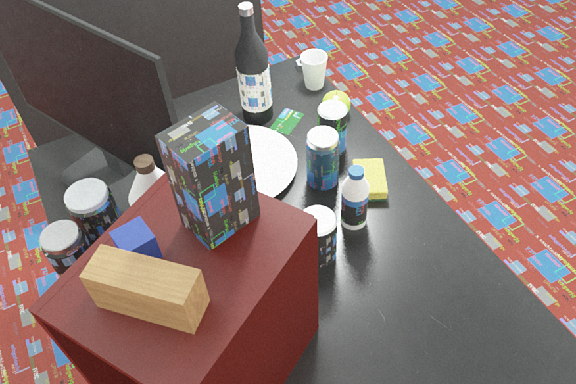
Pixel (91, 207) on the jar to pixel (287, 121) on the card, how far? Straight-line distance, pixel (91, 207) on the jar to pixel (287, 121) on the card: 53.7 centimetres.
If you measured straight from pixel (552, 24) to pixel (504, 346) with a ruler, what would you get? The vector from pixel (552, 24) to pixel (504, 346) has a length of 232.4 centimetres.
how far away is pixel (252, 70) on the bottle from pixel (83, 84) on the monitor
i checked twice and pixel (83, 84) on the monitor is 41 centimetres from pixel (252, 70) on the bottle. The segment joining pixel (83, 84) on the monitor and pixel (252, 70) on the bottle has a length of 41 centimetres.
